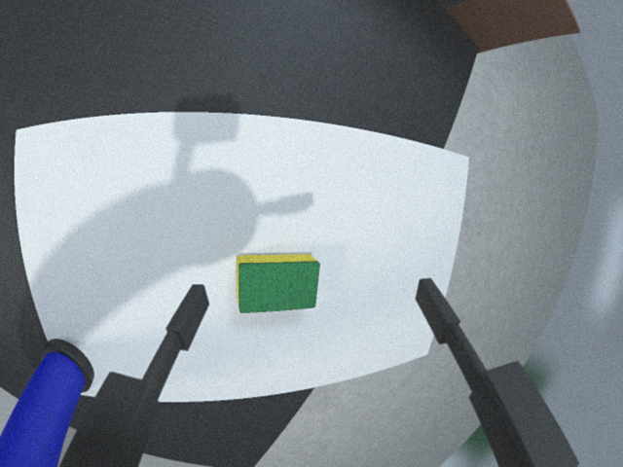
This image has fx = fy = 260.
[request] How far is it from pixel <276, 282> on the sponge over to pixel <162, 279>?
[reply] 133 mm
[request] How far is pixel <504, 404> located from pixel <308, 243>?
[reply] 272 mm
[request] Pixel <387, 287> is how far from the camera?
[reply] 374 mm
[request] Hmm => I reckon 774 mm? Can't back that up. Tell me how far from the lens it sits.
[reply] 374 mm
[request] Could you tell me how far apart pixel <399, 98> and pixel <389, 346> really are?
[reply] 392 mm
